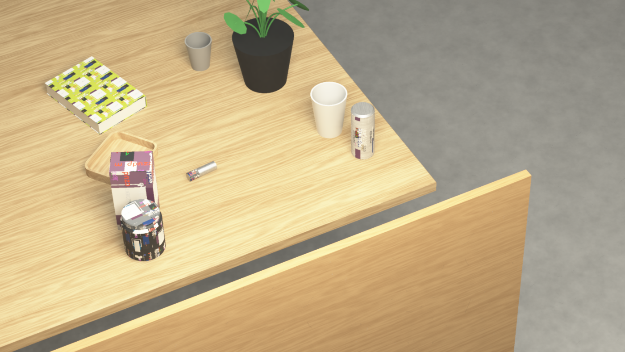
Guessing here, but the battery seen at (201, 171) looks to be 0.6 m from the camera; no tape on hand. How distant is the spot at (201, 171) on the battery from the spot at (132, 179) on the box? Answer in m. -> 0.25
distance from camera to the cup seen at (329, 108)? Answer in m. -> 3.52
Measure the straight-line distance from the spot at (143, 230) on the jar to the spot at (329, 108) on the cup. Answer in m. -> 0.54
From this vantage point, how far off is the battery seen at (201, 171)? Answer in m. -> 3.5
